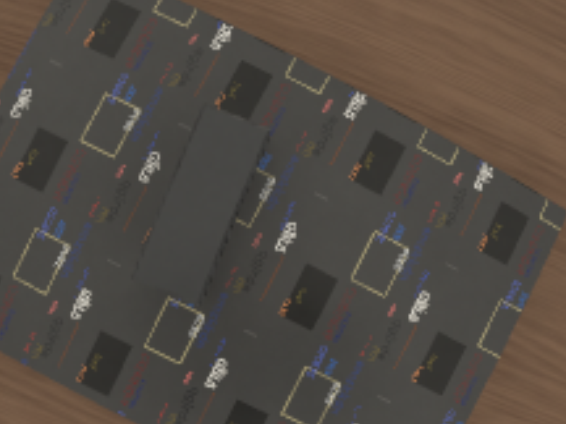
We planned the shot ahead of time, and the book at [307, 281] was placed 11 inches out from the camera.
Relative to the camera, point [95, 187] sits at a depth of 10.9 inches.
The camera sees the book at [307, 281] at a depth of 11 inches.
